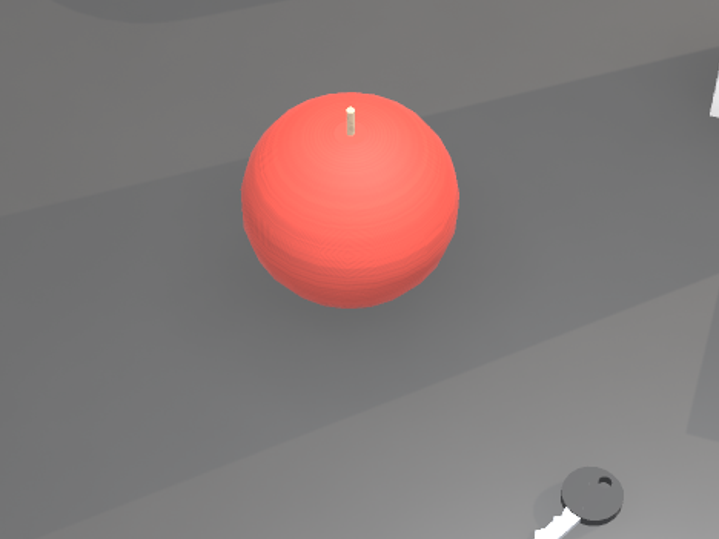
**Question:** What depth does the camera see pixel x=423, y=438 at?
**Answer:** 54.5 centimetres

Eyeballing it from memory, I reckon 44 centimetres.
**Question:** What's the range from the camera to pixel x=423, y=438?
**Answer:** 54.5 centimetres

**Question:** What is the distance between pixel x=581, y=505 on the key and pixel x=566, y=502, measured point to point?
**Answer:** 0.5 centimetres

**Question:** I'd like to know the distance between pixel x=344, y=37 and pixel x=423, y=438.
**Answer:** 17.4 centimetres

